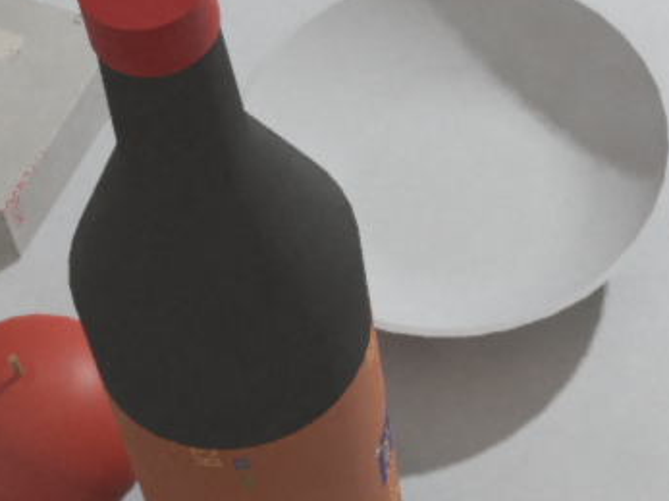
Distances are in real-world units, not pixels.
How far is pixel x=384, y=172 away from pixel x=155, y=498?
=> About 8.1 in apart.
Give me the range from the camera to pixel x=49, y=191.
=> That's 33.6 in.
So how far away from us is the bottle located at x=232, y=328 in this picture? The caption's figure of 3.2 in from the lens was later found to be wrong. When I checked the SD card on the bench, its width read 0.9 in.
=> I'd estimate 23.4 in.
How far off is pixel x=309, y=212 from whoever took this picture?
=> About 23.5 in from the camera.
